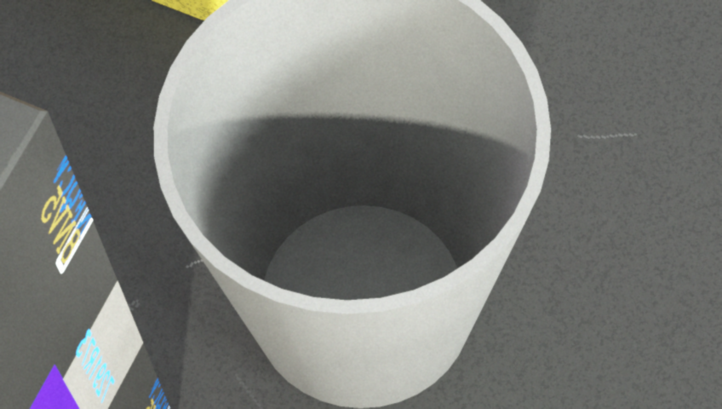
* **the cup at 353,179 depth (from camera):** 18 inches
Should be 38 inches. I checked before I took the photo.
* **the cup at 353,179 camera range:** 38 inches
